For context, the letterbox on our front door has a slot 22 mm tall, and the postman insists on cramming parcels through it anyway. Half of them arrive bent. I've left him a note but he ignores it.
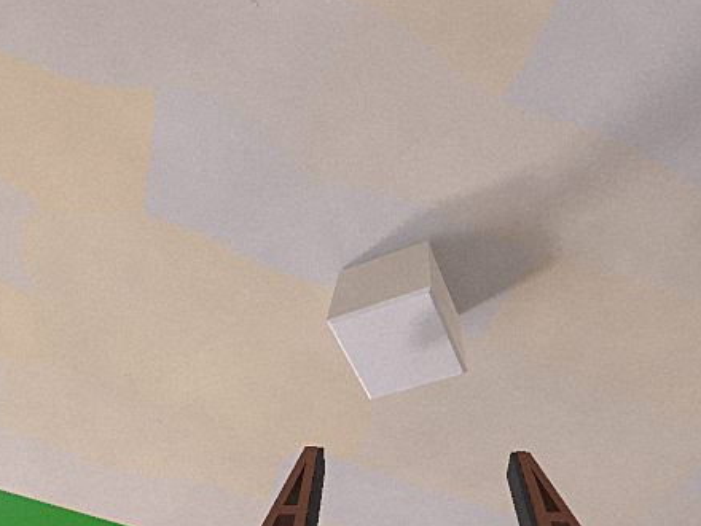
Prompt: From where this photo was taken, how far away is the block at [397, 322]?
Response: 151 mm

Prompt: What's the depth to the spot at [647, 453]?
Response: 209 mm

